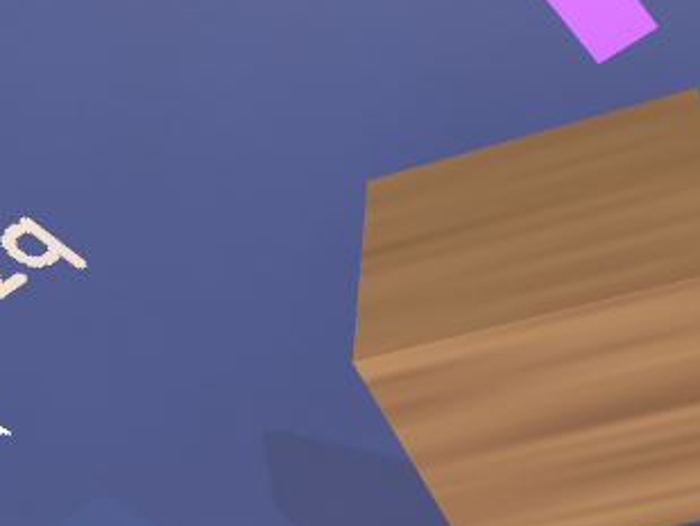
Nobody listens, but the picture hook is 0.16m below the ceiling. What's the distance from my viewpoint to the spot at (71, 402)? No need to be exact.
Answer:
0.14m
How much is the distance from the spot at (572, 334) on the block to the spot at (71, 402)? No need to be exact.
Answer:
0.06m
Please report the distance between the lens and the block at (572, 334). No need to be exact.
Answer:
0.1m
